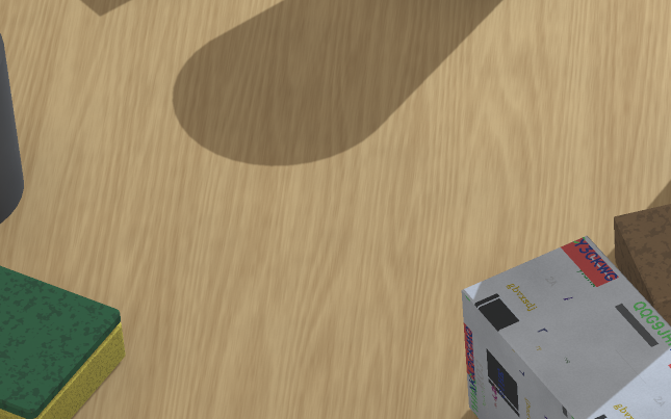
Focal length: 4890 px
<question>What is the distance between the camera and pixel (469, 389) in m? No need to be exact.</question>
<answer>2.1 metres</answer>
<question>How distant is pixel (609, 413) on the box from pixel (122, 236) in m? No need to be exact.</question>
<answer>0.3 metres</answer>
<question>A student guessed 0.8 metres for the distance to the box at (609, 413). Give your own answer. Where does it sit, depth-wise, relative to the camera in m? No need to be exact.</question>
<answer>2 metres</answer>
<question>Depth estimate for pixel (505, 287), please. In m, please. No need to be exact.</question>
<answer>2.1 metres</answer>
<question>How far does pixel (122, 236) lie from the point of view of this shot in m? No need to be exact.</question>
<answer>2.2 metres</answer>
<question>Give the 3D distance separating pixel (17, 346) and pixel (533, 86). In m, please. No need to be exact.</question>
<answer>0.3 metres</answer>
